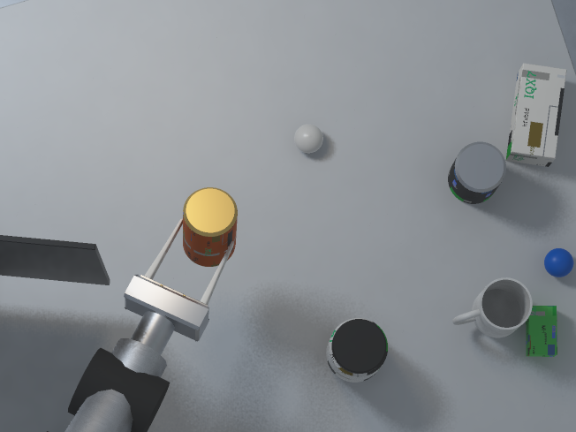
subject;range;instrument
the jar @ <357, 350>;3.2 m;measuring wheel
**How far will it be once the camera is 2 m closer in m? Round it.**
1.2

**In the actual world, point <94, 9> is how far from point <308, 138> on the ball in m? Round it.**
0.4

